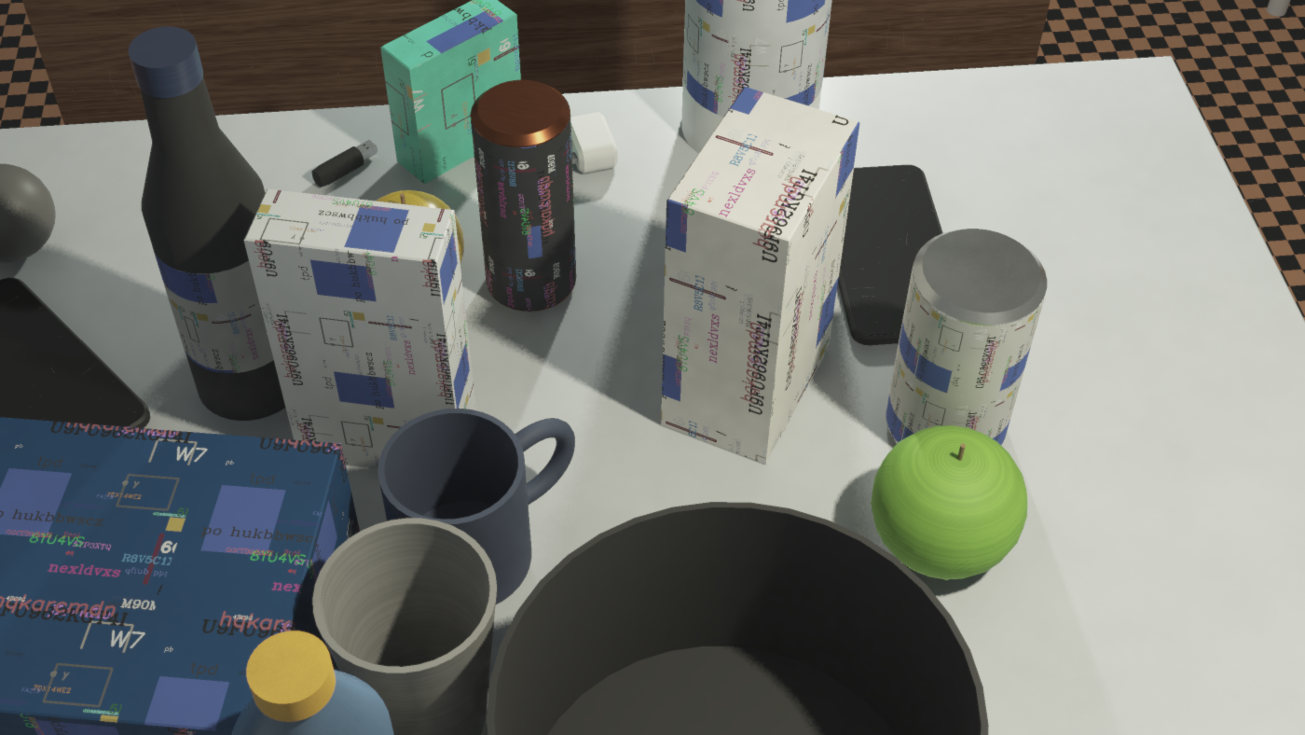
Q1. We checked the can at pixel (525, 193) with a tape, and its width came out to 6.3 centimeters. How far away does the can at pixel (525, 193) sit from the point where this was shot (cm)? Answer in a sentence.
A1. The depth is 107.4 centimeters.

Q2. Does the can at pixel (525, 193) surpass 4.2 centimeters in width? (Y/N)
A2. Y

